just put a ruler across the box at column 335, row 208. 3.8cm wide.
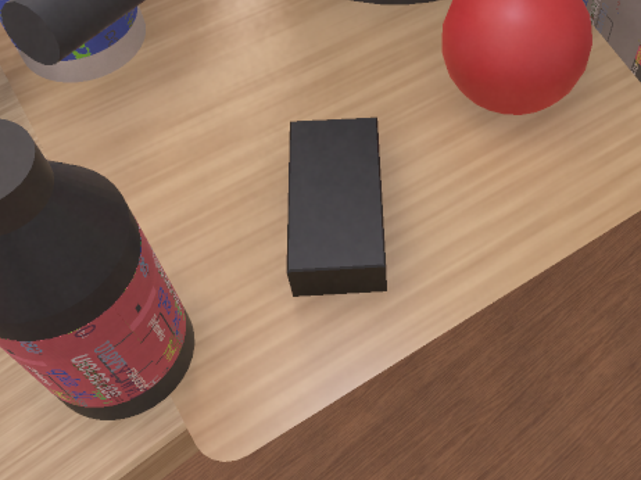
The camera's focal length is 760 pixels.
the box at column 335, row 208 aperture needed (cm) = 3.8
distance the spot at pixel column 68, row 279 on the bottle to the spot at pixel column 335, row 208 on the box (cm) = 11.7
